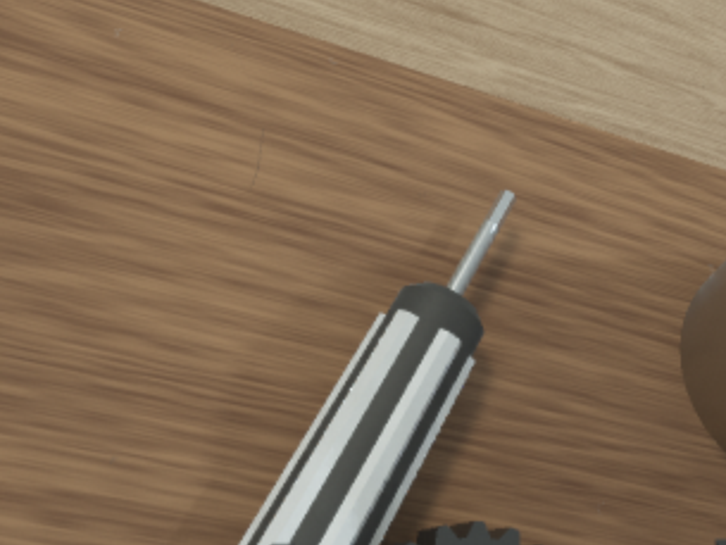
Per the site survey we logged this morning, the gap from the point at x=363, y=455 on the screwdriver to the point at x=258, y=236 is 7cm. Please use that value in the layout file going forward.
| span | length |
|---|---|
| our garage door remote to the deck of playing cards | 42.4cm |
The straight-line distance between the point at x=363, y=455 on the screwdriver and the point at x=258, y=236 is 7cm.
